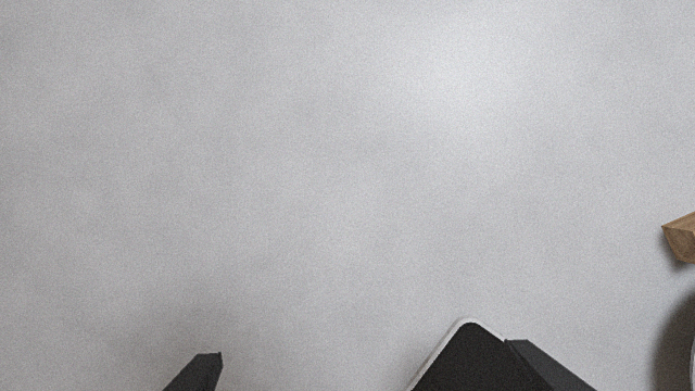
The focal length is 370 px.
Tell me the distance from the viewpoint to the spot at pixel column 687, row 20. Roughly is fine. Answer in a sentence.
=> The depth is 21 centimeters.
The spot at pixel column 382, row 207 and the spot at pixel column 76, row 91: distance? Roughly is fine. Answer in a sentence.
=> I get 21 centimeters.
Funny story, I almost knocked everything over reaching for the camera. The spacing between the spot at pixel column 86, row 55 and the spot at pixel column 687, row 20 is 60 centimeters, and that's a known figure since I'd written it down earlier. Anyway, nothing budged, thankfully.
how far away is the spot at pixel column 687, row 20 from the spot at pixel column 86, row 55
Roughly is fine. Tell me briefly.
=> Straight line: 60 centimeters.
